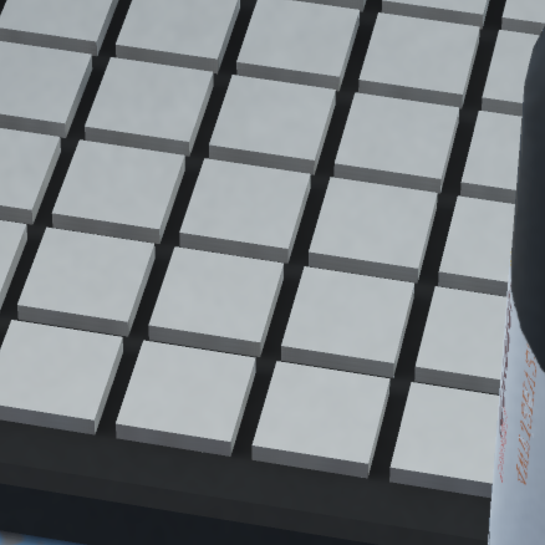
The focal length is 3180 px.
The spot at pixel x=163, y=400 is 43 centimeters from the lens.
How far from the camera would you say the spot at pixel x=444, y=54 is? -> 48 centimeters.
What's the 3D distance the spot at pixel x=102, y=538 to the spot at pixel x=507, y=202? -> 8 centimeters.
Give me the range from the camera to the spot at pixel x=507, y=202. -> 46.1 centimeters.
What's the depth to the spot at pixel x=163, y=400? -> 43 centimeters.
